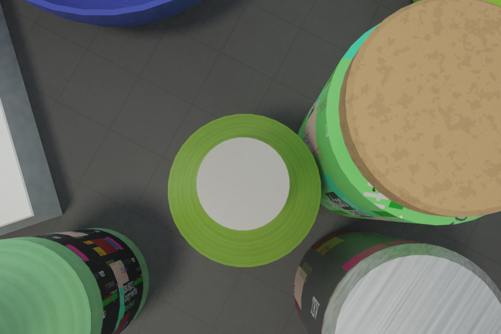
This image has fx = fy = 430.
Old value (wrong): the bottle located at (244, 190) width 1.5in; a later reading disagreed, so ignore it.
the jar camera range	5.6in
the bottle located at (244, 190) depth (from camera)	5.4in
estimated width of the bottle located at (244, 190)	2.5in
